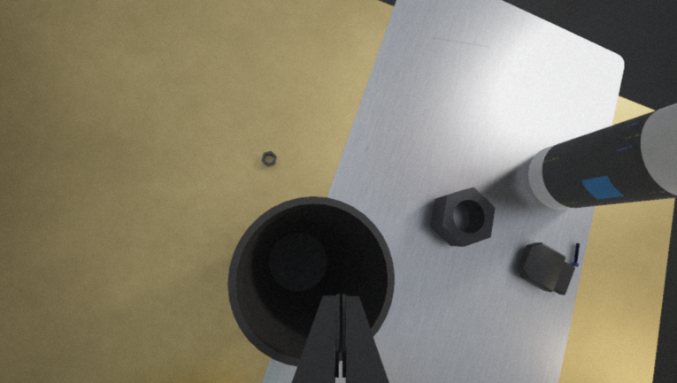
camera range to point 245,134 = 25.1 cm
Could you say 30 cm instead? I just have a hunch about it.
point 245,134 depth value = 25.1 cm
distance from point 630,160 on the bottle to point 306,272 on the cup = 21.1 cm
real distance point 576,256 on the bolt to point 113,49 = 38.3 cm
